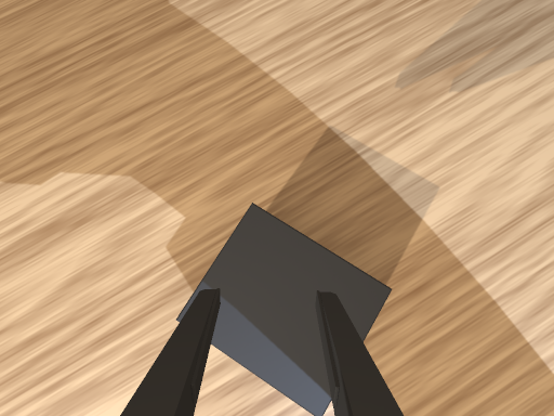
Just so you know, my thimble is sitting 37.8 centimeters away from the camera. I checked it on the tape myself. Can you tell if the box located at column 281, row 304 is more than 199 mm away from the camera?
no

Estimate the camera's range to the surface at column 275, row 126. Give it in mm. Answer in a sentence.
Its depth is about 218 mm.

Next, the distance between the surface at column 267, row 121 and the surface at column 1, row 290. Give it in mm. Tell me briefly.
Looks like 202 mm.

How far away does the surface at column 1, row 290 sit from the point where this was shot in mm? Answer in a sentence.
The depth is 200 mm.

